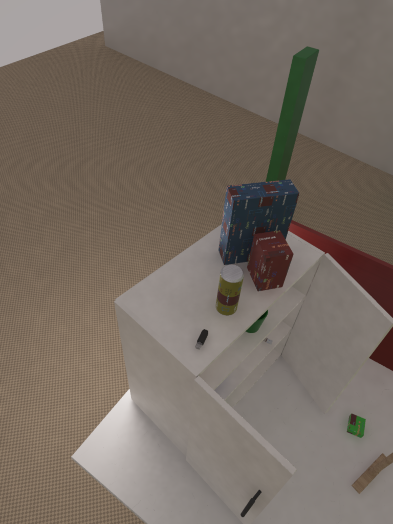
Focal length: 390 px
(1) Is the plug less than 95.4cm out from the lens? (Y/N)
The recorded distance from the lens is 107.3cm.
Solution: N
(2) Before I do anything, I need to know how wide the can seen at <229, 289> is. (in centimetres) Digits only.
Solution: 6.2
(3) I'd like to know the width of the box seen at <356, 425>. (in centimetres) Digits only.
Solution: 6.7
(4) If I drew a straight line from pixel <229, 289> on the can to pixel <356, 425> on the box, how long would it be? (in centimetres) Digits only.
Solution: 101
